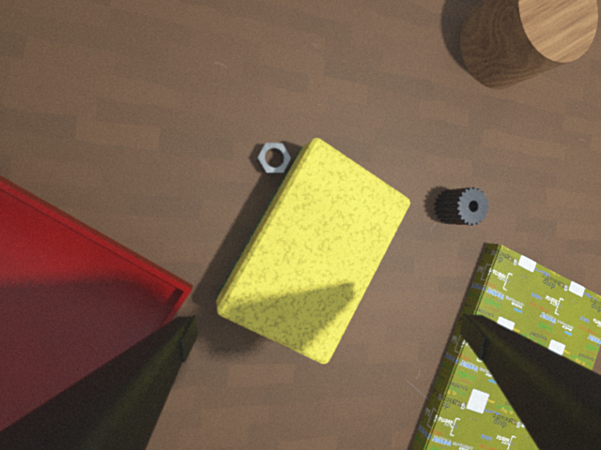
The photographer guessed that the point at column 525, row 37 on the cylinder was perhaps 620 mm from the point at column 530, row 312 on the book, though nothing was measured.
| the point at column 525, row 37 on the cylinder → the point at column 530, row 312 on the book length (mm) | 175 |
